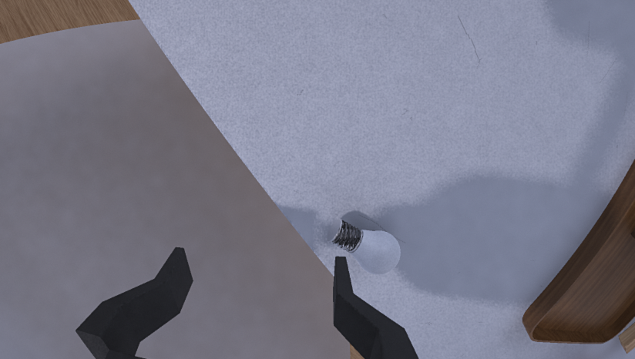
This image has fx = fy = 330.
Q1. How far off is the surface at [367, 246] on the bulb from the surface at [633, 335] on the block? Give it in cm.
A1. Approximately 40.7 cm.

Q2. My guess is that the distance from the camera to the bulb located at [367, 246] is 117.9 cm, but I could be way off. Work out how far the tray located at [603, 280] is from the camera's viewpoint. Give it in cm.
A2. Approximately 20.9 cm.

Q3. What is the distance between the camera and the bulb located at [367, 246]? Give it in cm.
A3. Approximately 16.8 cm.

